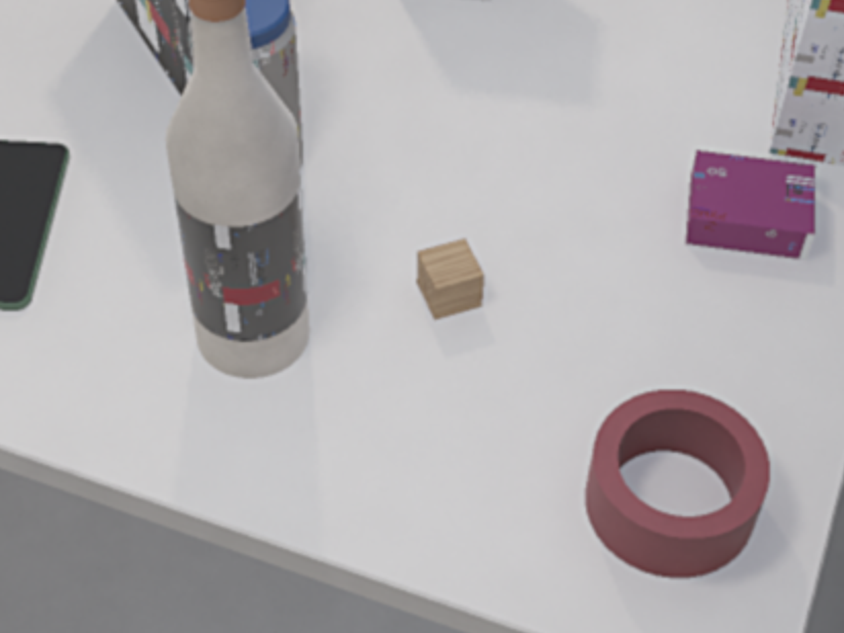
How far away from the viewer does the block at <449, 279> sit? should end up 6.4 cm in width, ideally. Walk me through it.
Physical span ~ 4.6 cm
Edges: (418, 288), (481, 270)
Span in the image = sqrt((481 - 418)**2 + (288 - 270)**2) = 66 px
Focal length ~ 1570 px
Distance from the camera = focal length * physical span / span in the image = 1570 * 4.6 / 66 = 109.4 cm
